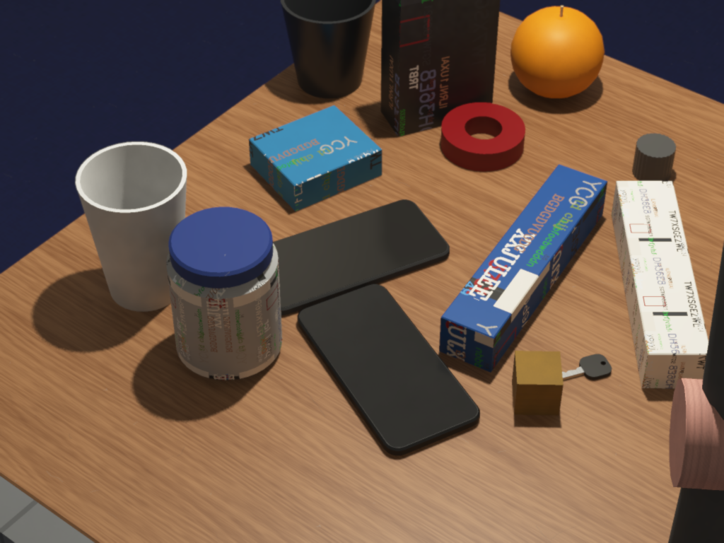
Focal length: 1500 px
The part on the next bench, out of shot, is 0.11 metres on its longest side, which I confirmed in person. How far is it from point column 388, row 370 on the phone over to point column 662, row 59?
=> about 1.863 metres
